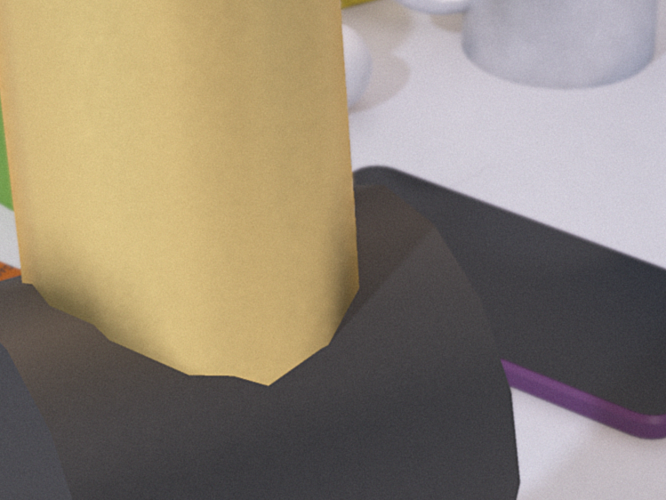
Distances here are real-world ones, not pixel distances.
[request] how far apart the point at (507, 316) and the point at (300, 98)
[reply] The point at (507, 316) and the point at (300, 98) are 33.5 cm apart.
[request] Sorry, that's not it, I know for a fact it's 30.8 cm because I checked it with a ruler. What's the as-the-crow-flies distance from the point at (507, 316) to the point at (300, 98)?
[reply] Taking depth into account, the point at (507, 316) and the point at (300, 98) are 30.8 cm apart.
